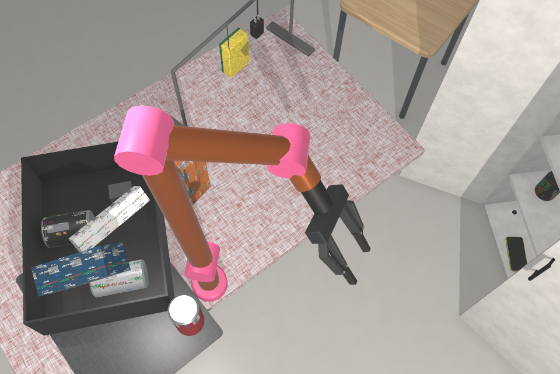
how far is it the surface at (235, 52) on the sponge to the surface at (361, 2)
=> Roughly 101.7cm in a straight line.
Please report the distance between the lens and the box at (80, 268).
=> Maybe 116.7cm.
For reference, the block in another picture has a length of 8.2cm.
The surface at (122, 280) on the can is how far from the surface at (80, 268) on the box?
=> I'd say 13cm.
